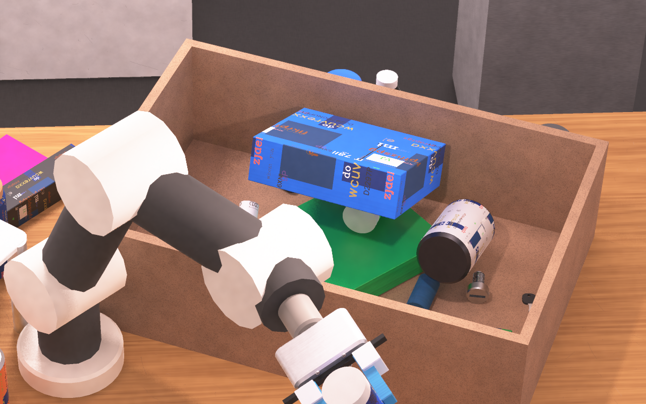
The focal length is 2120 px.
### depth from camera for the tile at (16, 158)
2.98 metres

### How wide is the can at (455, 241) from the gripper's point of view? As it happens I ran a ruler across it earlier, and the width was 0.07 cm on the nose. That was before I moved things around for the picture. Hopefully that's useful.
That 0.07 cm doesn't fit this picture. I'd estimate 0.07 metres.

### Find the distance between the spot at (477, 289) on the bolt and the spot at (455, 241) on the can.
0.1 metres

